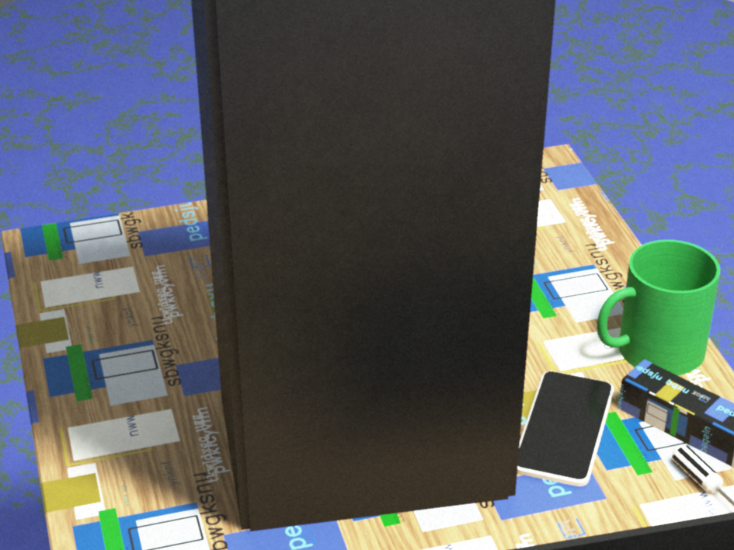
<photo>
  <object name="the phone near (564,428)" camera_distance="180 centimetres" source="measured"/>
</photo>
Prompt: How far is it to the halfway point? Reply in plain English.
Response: Going by the figure you gave, it's 90 centimetres.

